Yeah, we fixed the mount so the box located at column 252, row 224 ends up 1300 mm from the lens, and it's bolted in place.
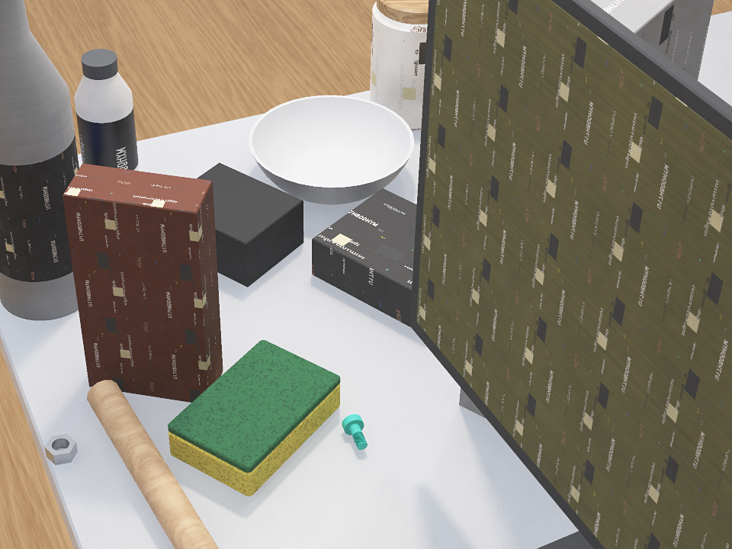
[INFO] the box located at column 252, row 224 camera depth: 1300 mm
